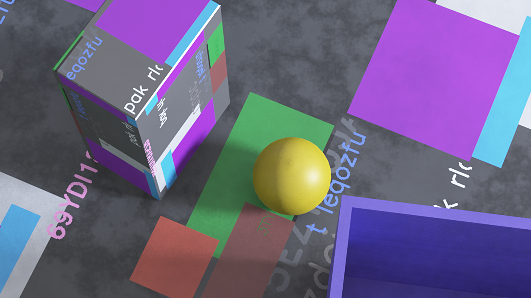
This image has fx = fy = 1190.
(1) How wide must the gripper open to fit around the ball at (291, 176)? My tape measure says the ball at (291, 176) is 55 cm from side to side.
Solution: Roughly 55 mm. The 55 cm figure must have the wrong number or unit.
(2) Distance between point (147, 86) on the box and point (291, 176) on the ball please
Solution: 144 mm.
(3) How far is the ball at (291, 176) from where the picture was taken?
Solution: 833 mm.
